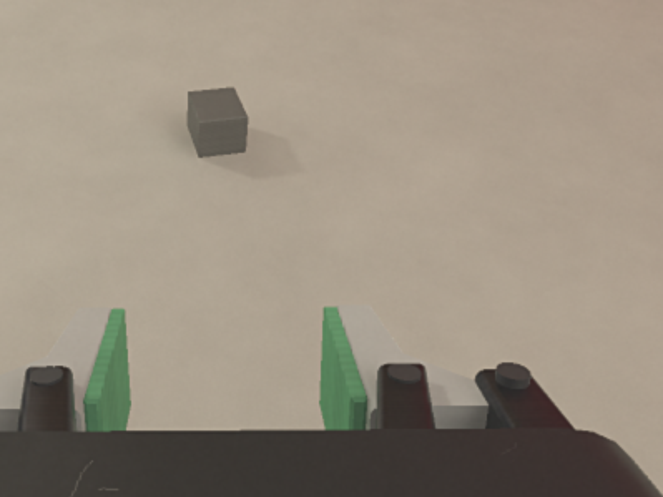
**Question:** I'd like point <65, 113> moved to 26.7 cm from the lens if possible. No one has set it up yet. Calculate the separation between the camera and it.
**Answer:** 37.1 cm

